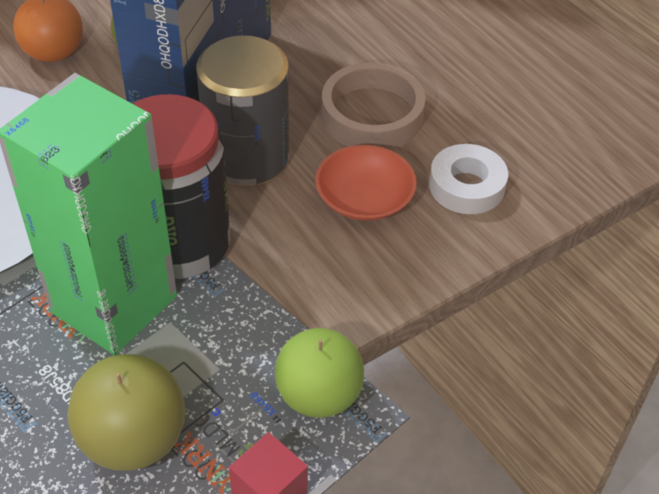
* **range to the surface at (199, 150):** 75 centimetres
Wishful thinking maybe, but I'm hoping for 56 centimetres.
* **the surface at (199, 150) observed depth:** 75 centimetres
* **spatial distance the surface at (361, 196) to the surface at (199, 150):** 19 centimetres
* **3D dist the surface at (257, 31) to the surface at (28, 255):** 32 centimetres
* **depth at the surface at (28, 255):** 83 centimetres
